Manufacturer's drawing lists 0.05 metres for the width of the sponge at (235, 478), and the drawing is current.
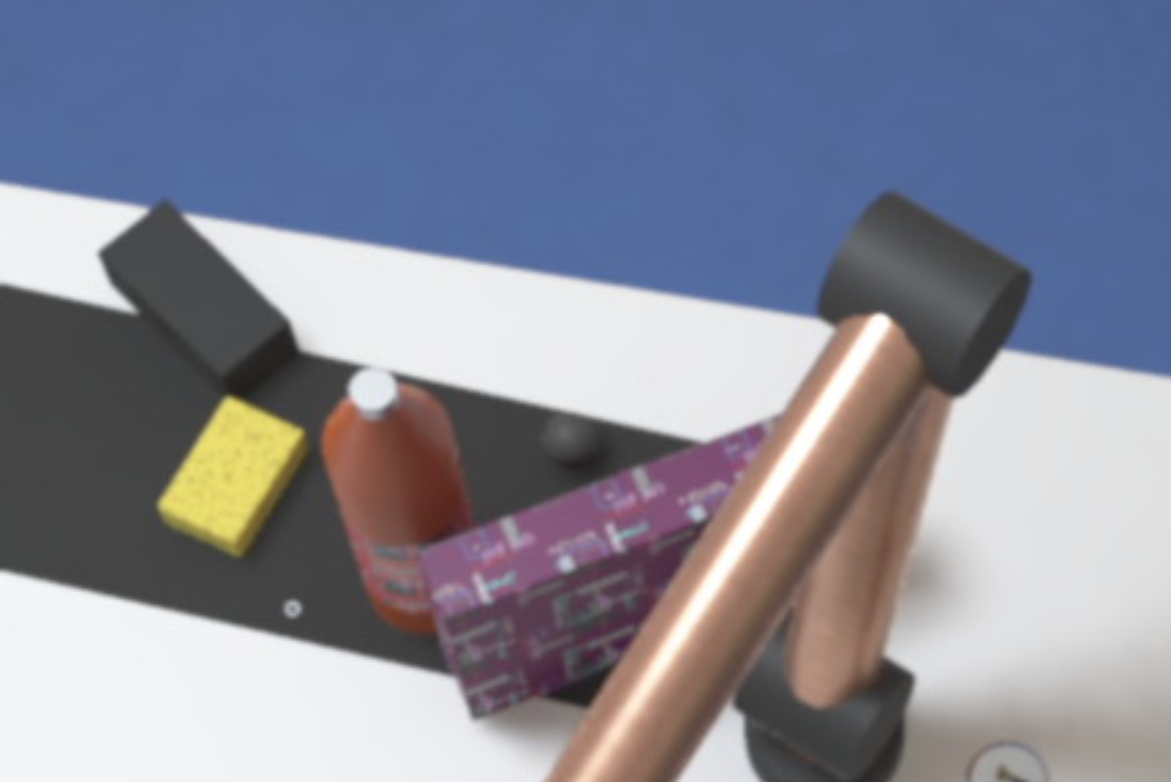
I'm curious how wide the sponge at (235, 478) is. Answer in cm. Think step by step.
Physical size = 5.0 cm (from the question)
So the width is 5.0 cm.
